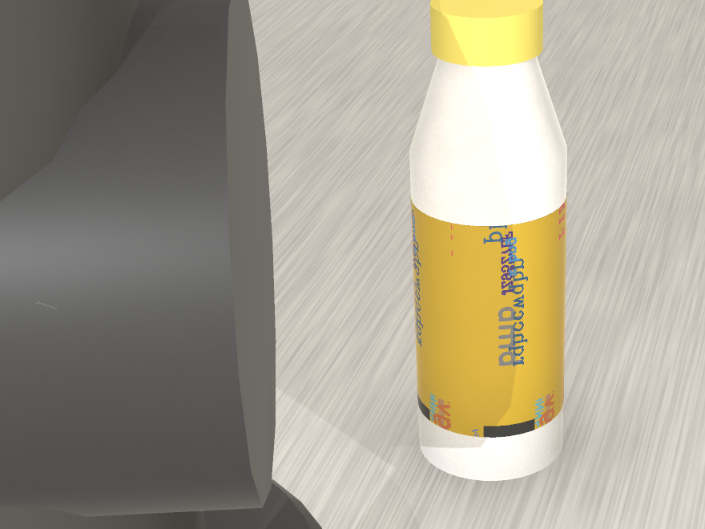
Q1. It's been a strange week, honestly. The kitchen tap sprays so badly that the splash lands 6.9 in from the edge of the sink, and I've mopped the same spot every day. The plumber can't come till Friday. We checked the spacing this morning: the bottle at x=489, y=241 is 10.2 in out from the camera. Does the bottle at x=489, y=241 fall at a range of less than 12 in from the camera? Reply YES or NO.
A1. YES

